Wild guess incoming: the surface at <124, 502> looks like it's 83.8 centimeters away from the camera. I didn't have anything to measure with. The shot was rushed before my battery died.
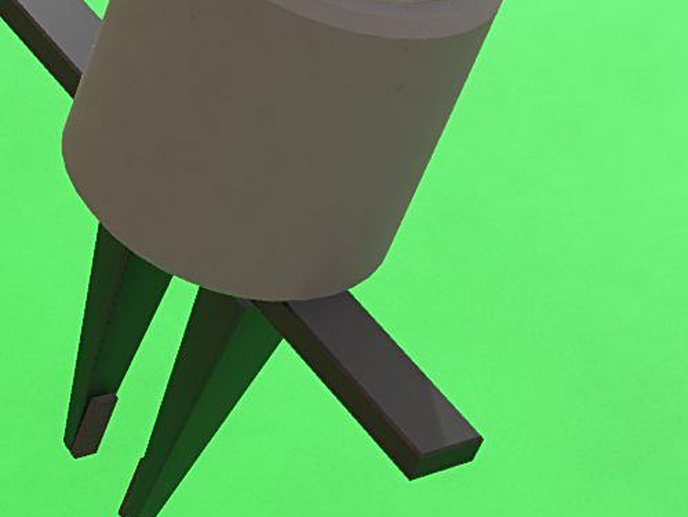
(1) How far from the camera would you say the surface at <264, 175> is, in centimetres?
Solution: 43.3 centimeters.
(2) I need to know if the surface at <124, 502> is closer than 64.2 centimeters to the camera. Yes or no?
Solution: Yes.
